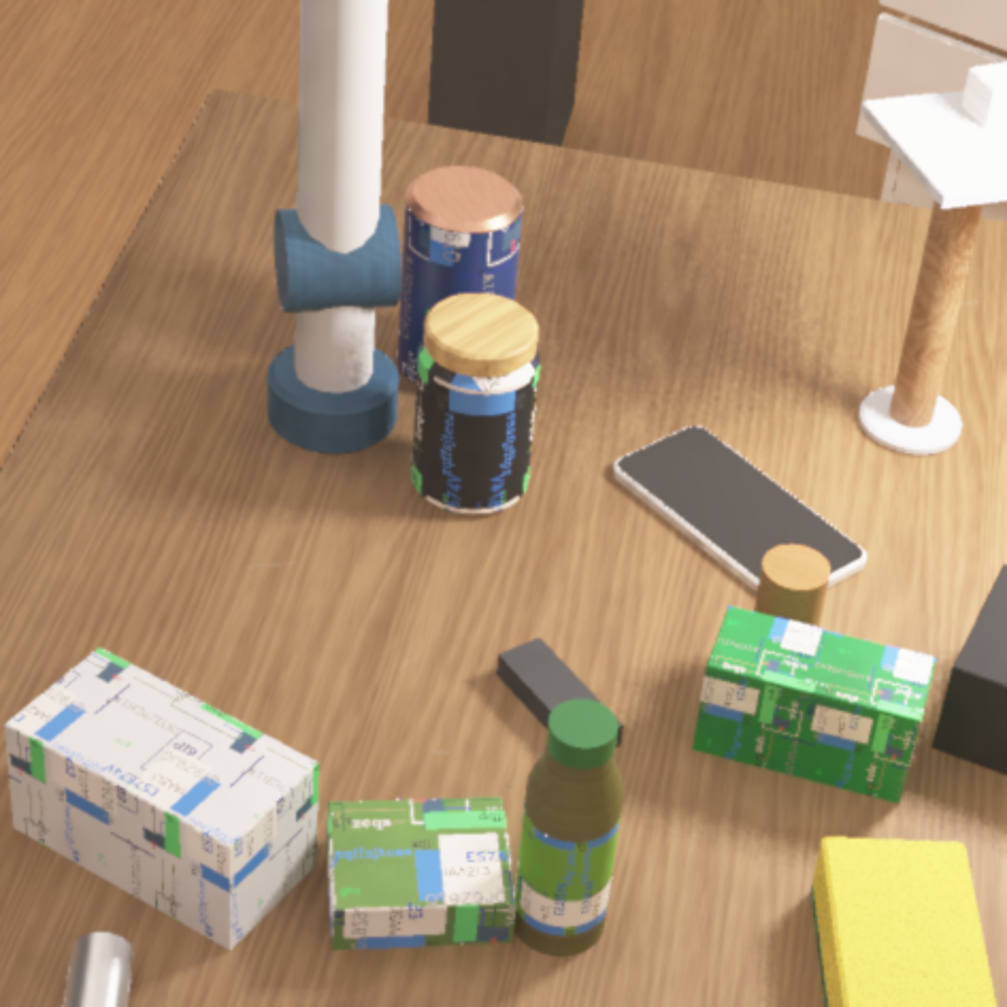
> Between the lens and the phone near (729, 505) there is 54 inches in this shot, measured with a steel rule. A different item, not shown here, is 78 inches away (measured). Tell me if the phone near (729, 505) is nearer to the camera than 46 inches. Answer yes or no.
no
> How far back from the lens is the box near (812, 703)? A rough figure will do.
about 47 inches
